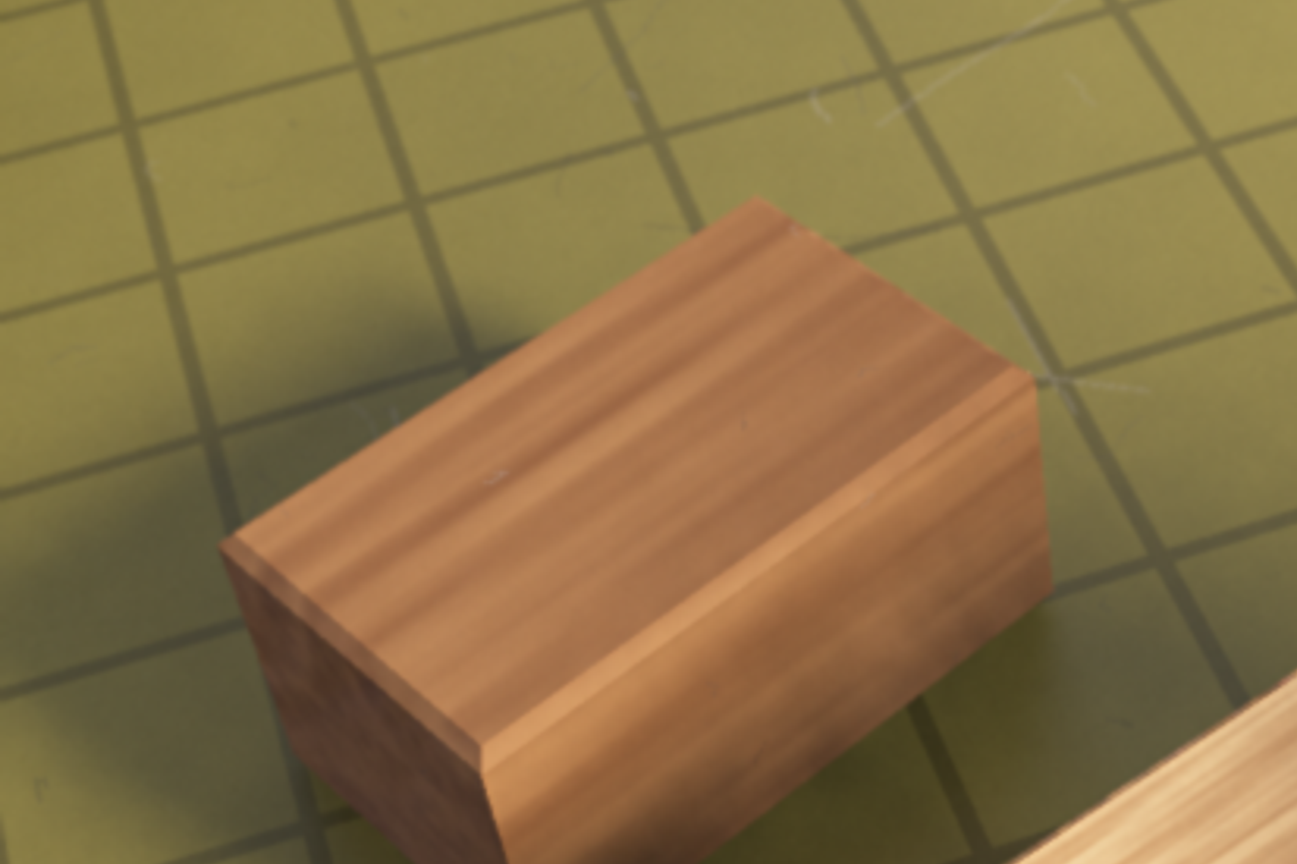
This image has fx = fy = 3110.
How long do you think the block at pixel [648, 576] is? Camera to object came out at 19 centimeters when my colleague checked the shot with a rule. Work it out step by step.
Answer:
Depth = 19.0 cm (your figure)
Endpoints: (341, 793), (954, 323)
Span in pixels = √((954 - 341)² + (793 - 323)²) = 772 px
Real span = depth · span in pixels / focal length = 19.0 · 772 / 3110 = 4.7 cm
